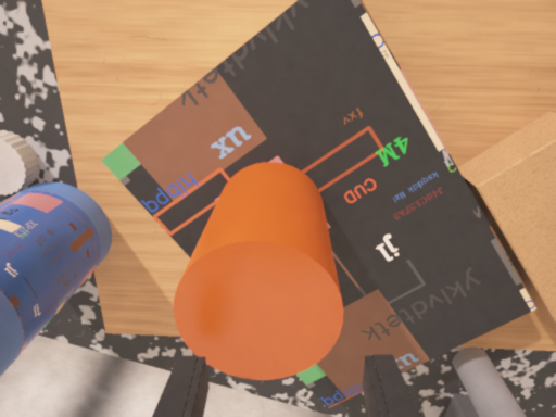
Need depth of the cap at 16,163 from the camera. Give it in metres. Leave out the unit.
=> 0.209
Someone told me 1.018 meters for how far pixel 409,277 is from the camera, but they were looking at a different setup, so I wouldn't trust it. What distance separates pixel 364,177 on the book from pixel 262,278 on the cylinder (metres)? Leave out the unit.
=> 0.093
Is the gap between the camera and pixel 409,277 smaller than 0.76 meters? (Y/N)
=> Y
